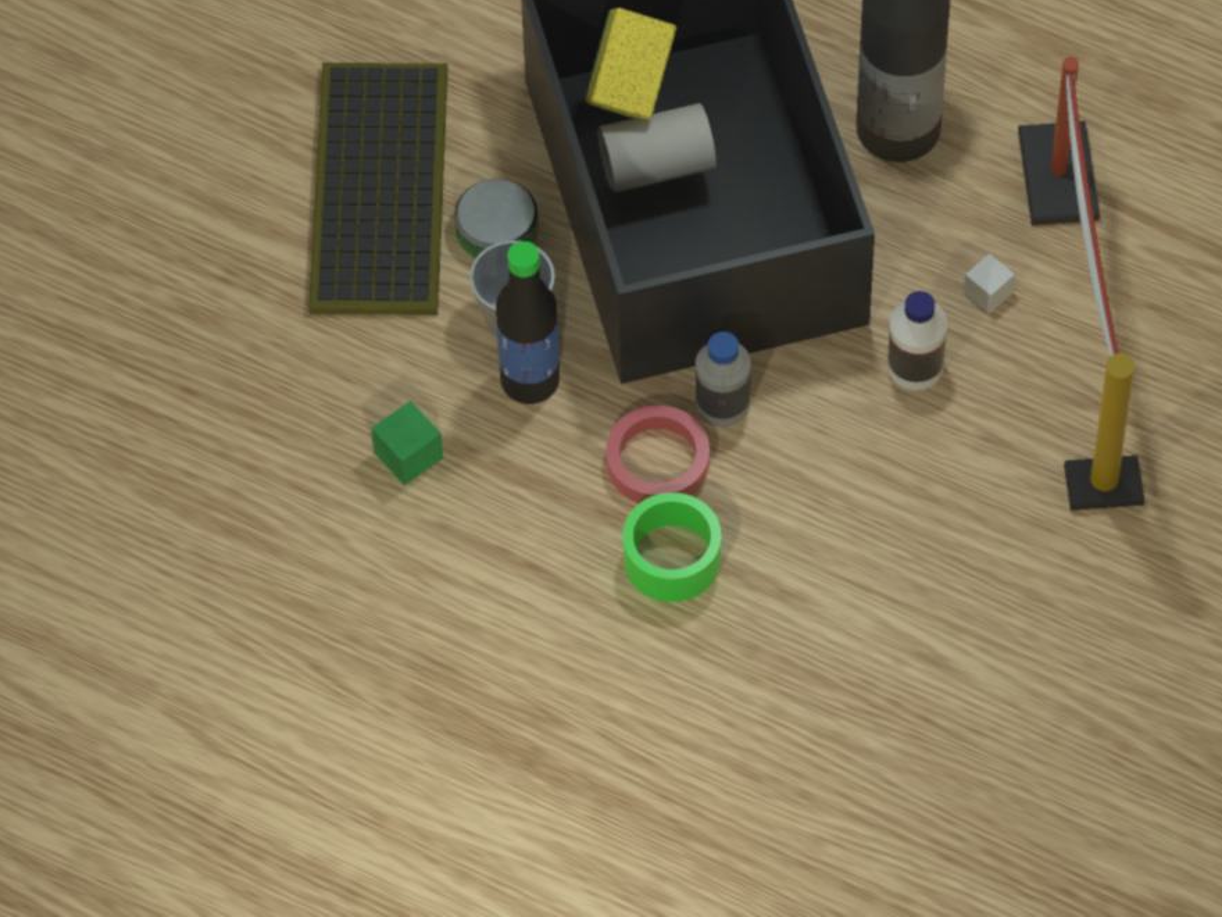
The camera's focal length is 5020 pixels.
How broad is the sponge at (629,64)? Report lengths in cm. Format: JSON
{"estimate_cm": 7}
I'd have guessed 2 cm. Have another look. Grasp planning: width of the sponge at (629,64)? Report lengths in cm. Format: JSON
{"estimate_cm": 7}
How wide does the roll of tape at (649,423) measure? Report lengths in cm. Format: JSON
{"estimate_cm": 10}
